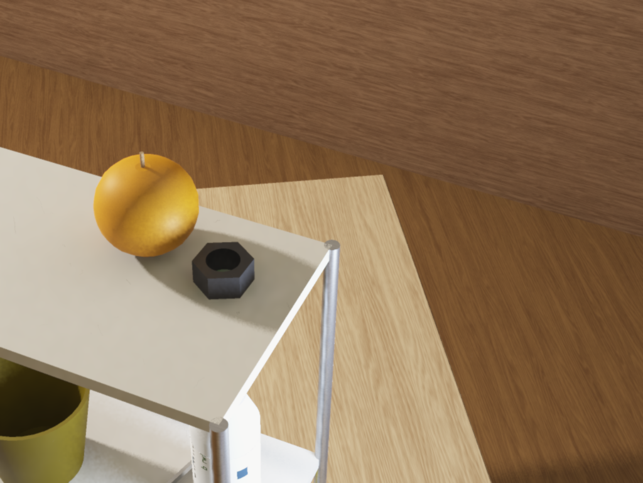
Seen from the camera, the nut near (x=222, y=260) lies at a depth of 63.2 cm.
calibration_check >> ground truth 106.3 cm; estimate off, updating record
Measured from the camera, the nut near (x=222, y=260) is 106.3 cm away.
